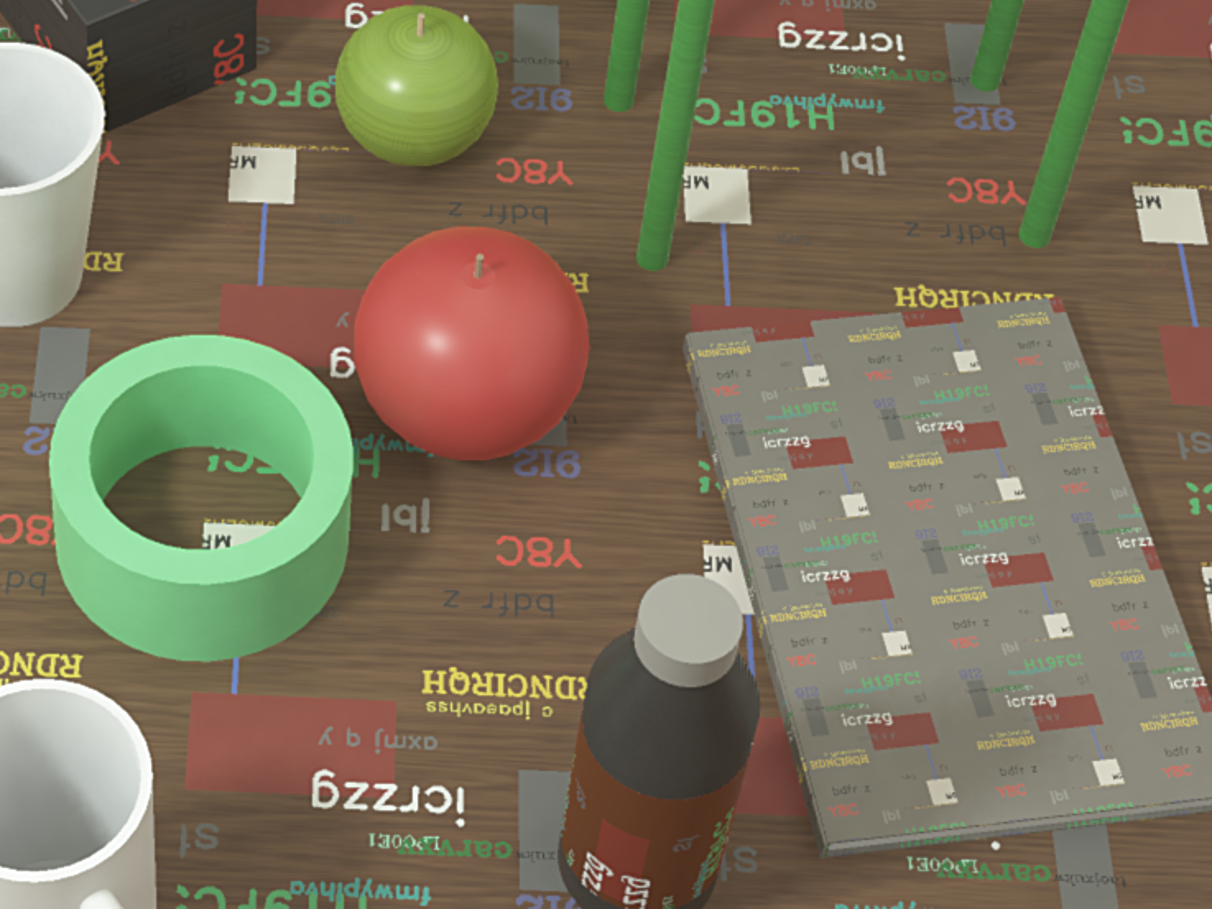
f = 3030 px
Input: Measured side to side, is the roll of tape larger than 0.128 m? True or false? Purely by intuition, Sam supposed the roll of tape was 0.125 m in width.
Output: false
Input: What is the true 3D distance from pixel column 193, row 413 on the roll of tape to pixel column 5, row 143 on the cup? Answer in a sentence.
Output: Measured point to point, pixel column 193, row 413 on the roll of tape and pixel column 5, row 143 on the cup are 0.129 m apart.
